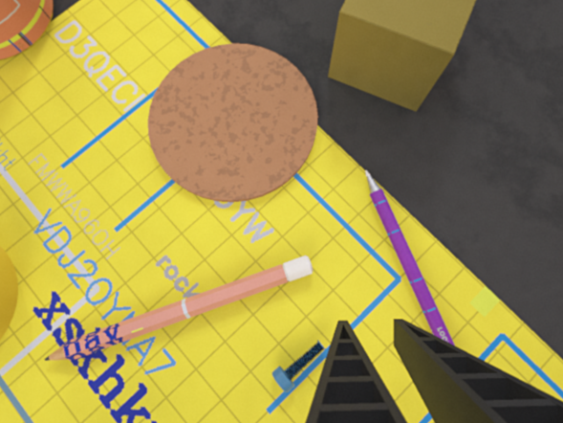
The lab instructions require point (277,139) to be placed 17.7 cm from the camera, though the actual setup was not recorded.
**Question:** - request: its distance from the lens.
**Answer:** ~22 cm

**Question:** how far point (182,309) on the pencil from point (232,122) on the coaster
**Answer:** ~10.3 cm

